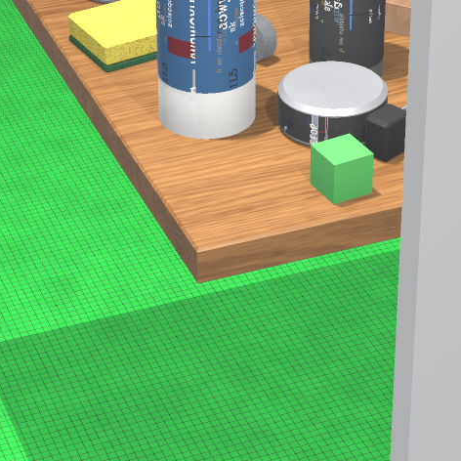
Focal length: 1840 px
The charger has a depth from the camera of 4.5 ft.
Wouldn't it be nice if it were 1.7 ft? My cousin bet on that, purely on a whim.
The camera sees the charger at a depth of 4.5 ft.
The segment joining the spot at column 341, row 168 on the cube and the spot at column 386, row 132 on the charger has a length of 0.2 ft.
